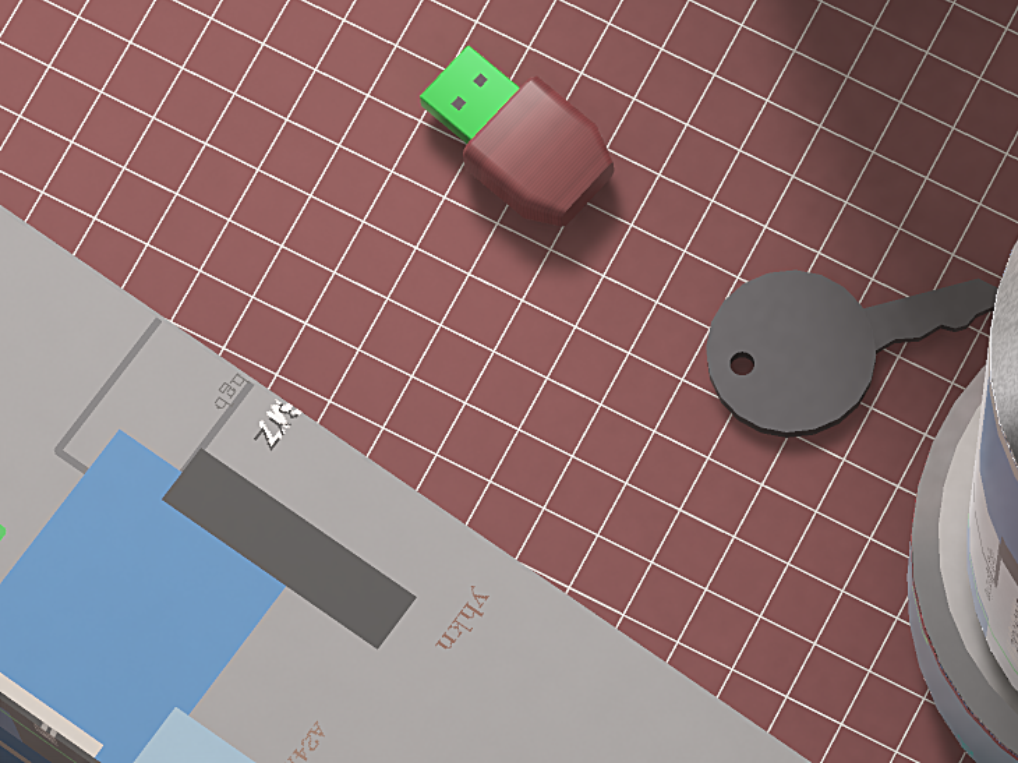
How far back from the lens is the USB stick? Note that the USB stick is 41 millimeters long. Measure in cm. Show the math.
Real span: about 4.1 cm (given)
Endpoints: (442, 73), (591, 197)
Span in pixels = sqrt((591 - 442)^2 + (197 - 73)^2) = 194 px
Focal length: about 6310 px
Distance from the camera = focal length * real span / span in pixels = 6310 * 4.1 / 194 = 133.4 cm
